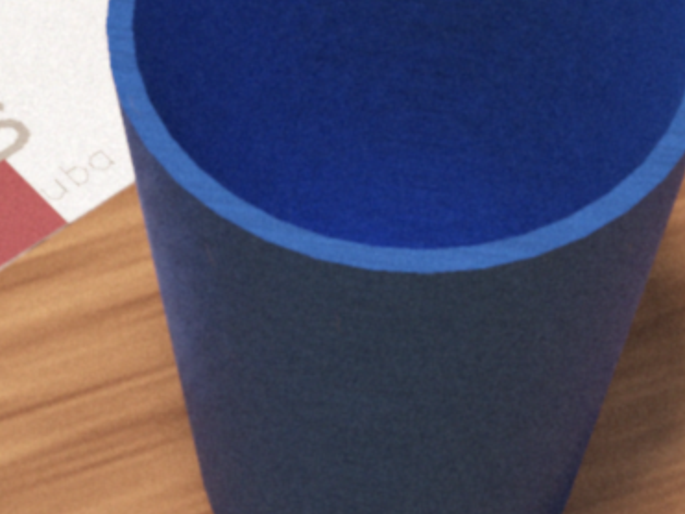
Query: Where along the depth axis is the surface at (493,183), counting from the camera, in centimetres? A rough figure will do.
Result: 51
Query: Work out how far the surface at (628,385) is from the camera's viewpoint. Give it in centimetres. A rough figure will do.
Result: 53
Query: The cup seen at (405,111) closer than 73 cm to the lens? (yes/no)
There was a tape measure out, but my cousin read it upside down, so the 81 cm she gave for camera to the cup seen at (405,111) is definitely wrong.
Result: yes
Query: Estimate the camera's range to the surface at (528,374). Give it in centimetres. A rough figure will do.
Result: 46
